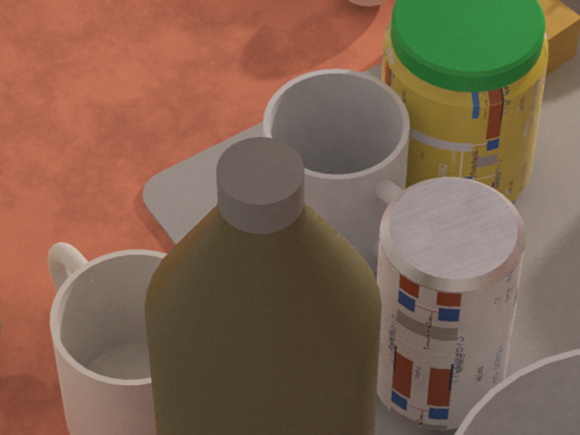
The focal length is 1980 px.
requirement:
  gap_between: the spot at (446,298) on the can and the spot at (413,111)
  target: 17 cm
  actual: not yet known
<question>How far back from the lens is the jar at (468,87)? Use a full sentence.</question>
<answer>Measured from the camera, the jar at (468,87) is 96.8 cm away.</answer>
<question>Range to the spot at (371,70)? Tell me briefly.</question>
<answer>The spot at (371,70) is at a depth of 111.9 cm.</answer>
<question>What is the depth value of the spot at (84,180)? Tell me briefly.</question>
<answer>The spot at (84,180) sits 107.3 cm from the camera.</answer>
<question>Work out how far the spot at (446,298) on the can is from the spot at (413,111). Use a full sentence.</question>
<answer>The direct distance between the spot at (446,298) on the can and the spot at (413,111) works out to 14.3 cm.</answer>
